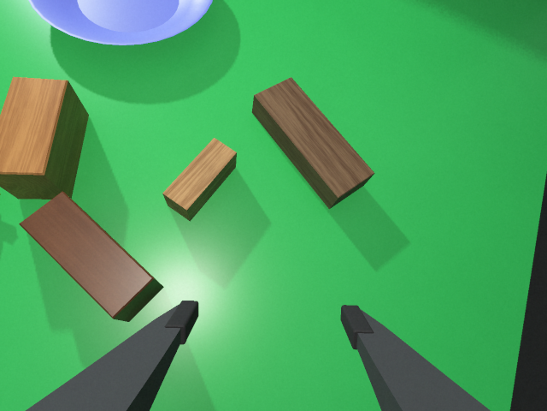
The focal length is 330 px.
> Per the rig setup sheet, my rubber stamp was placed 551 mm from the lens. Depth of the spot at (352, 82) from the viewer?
358 mm.
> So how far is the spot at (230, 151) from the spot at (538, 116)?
363 mm.
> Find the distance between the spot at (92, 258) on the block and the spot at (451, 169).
329 mm.
